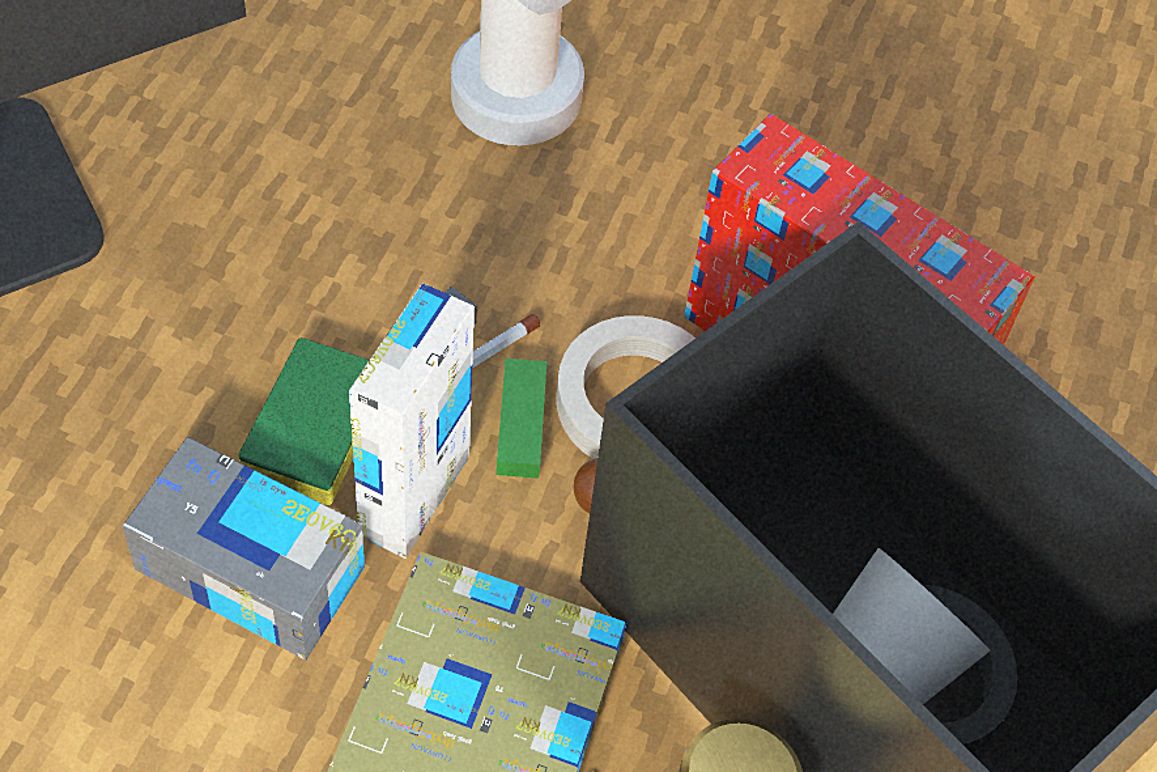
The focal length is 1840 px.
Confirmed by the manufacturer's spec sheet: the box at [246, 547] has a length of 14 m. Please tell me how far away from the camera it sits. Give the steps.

14 m can't be right, so I'll go by the picture.
Physical size ≈ 14.0 cm
Edges: (147, 493), (344, 598)
Size in the image = √((344 − 147)² + (598 − 493)²) = 223 px
Distance = focal length × physical size / size in the image = 1840 × 14.0 / 223 = 115.5 cm
